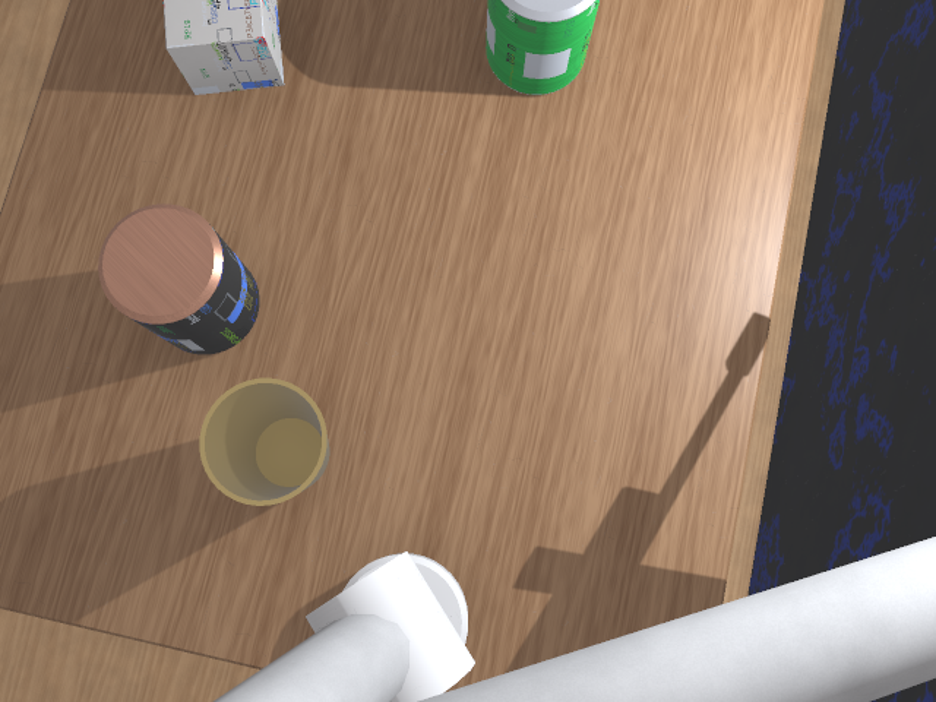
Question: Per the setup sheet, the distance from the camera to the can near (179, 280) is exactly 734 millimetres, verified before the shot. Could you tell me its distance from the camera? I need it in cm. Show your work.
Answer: Depth = 73.4 cm (as stated)
So the depth is 73.4 cm.
